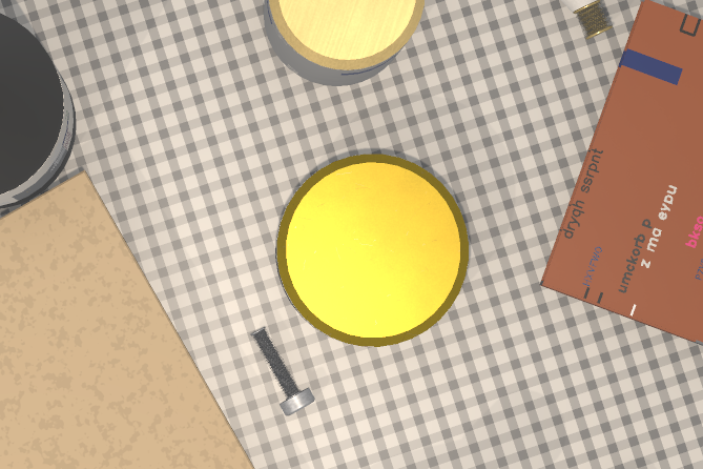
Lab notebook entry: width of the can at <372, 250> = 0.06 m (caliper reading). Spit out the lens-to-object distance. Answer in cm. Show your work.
Real span = 6.0 cm (your figure)
Edge pixels: (275, 250), (468, 250)
Span in the image = 468 - 275 = 193 px
Focal length ≈ 3590 px
Depth = focal length × real span / span in the image = 3590 × 6.0 / 193 = 111.6 cm
